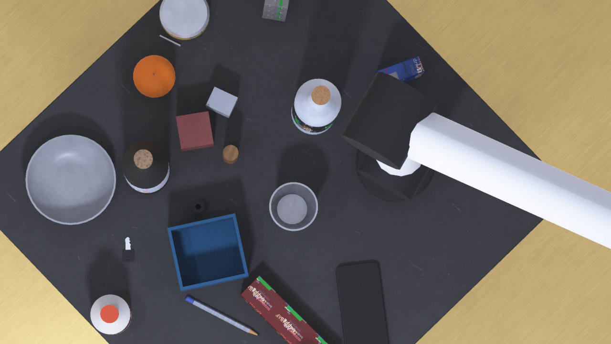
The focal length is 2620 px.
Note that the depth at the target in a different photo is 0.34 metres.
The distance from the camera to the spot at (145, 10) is 5.37 metres.
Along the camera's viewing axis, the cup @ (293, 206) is 4.46 metres out.
